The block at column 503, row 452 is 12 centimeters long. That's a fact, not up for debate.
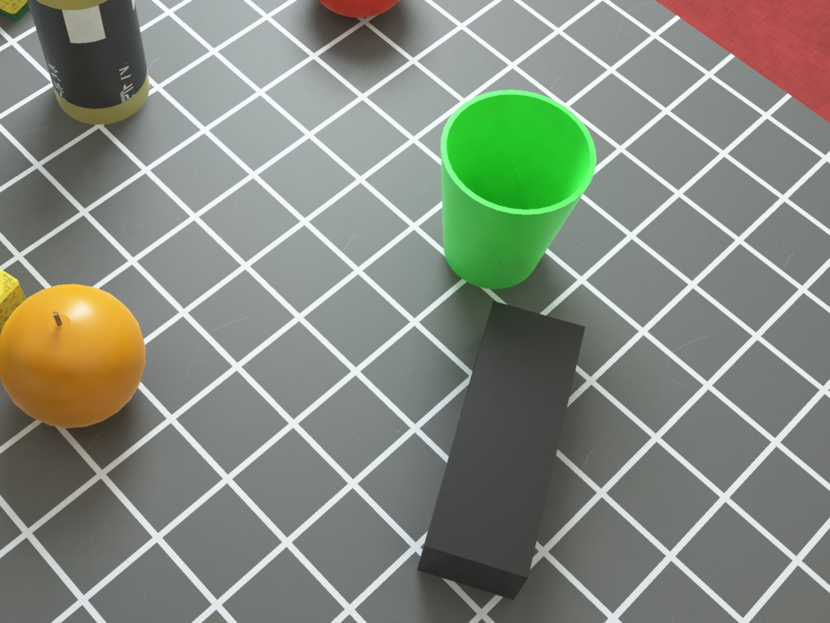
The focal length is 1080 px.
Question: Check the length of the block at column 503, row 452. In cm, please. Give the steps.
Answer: Actual size = 12.0 cm (from the question)
So the length is 12.0 cm.
